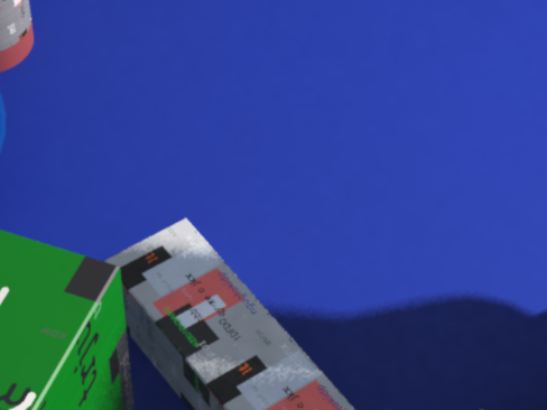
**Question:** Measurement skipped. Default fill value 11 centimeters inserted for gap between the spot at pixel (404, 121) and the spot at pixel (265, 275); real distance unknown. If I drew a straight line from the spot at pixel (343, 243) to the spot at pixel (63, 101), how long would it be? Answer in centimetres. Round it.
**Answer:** 18 centimeters

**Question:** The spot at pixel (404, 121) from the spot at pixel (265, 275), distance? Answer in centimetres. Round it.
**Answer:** 13 centimeters

